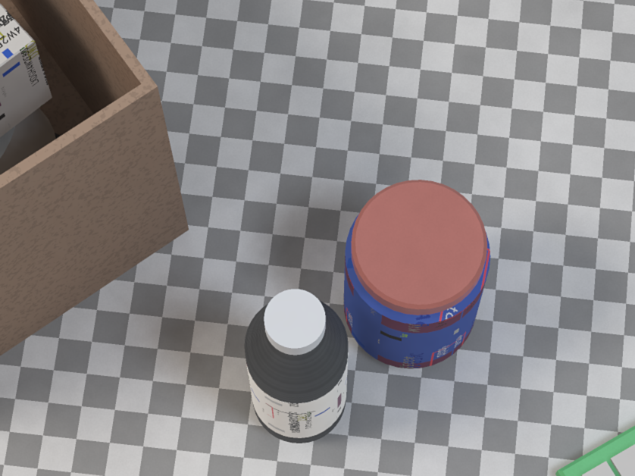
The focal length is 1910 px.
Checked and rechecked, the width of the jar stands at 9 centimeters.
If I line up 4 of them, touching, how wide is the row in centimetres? 36 centimeters
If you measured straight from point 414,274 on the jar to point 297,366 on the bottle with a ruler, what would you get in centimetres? roughly 10 centimeters
